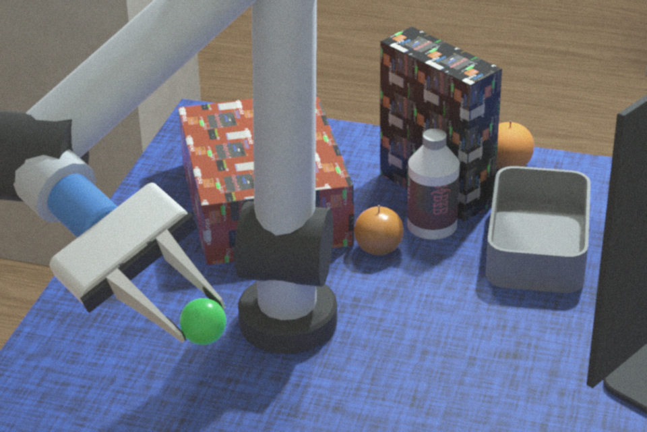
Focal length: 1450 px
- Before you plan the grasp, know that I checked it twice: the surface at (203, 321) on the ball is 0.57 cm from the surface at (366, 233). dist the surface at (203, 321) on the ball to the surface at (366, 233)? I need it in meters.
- Roughly 0.57m. The 0.57 cm figure must have the wrong number or unit.
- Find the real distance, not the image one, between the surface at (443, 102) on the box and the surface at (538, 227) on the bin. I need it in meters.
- 0.21m
